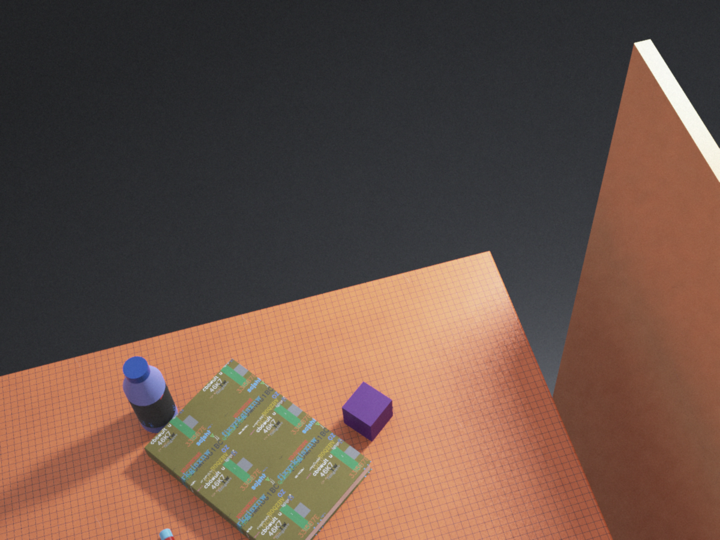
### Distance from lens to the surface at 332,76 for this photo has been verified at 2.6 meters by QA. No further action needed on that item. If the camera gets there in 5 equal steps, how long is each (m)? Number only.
0.52

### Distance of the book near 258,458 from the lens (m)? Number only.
1.25

